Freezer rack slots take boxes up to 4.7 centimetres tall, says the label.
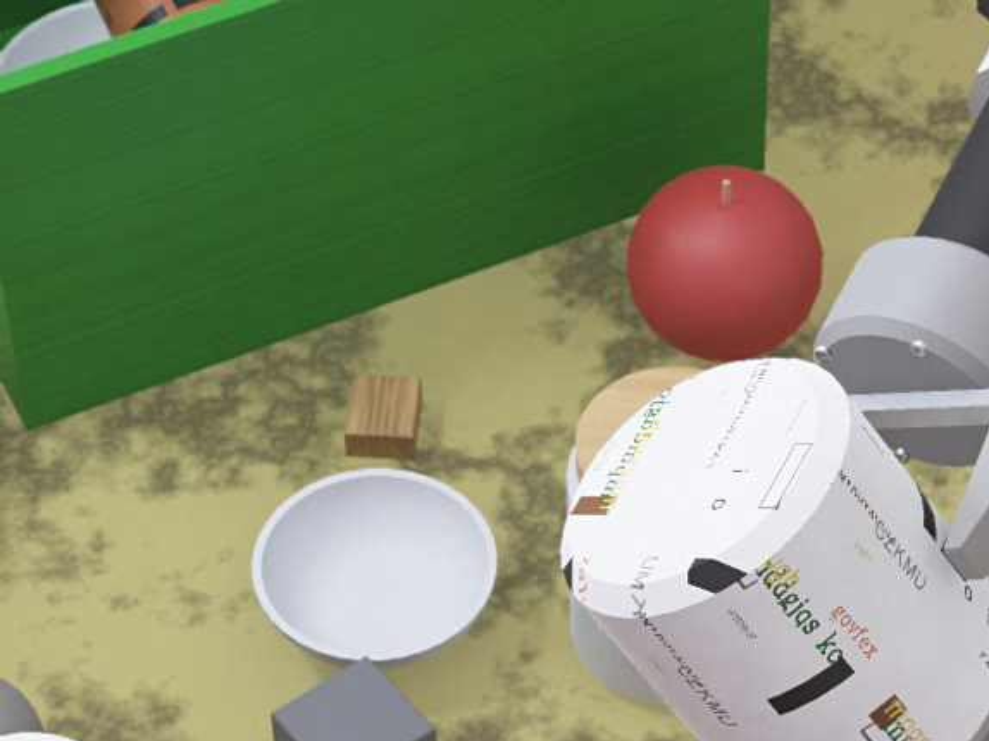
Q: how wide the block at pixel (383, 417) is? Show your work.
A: Distance ≈ 160.6 cm
Opposite edges: (347, 415), (419, 419)
Span in the image = √((419 − 347)² + (419 − 415)²) = 72 px
Focal length ≈ 4450 px
Actual span = distance × span in the image / focal length = 160.6 × 72 / 4450 = 2.6 cm
